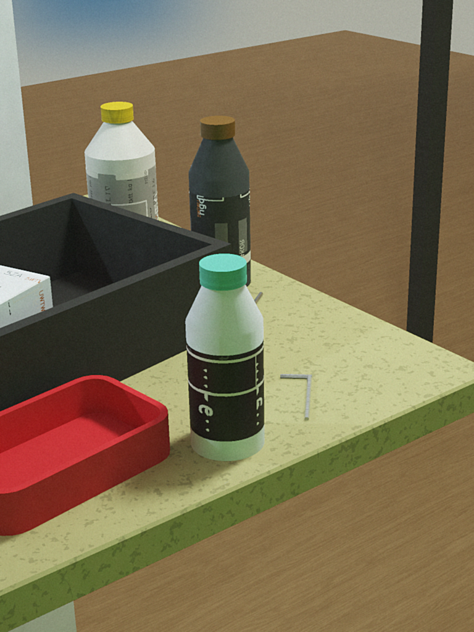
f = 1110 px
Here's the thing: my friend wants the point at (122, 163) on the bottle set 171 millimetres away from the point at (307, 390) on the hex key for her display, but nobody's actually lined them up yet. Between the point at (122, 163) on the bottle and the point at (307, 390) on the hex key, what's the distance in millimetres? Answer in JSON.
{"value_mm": 331}
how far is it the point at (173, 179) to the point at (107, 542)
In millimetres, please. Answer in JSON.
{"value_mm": 3685}
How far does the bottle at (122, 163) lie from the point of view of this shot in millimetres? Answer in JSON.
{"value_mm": 1028}
